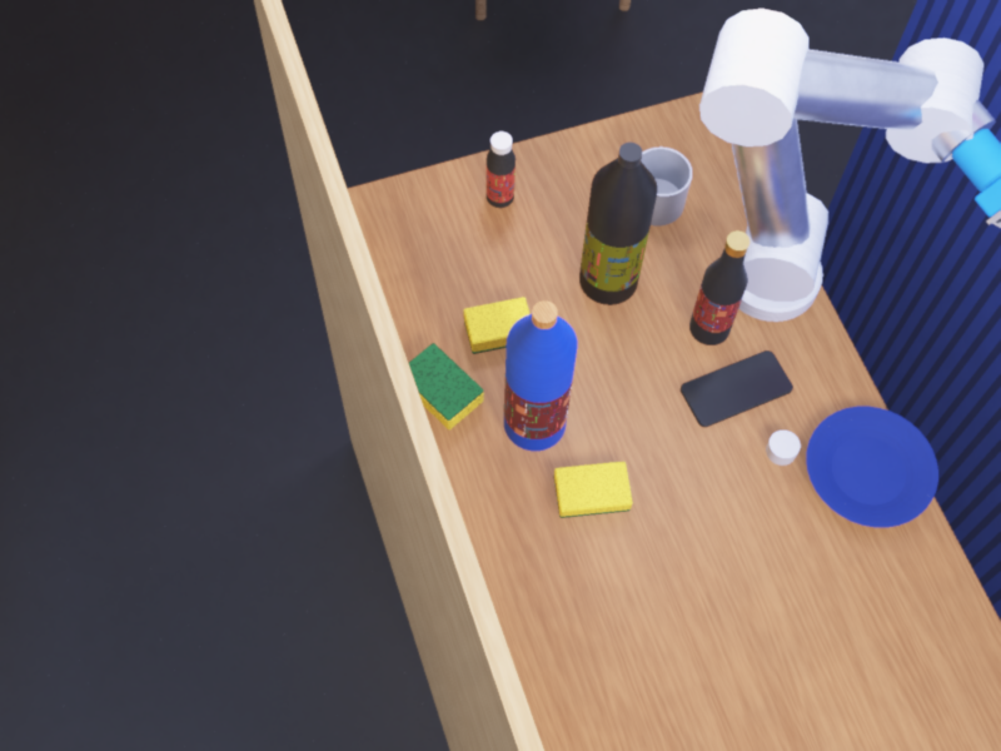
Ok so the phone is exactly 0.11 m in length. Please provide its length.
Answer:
0.11 m
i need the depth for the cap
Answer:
1.29 m
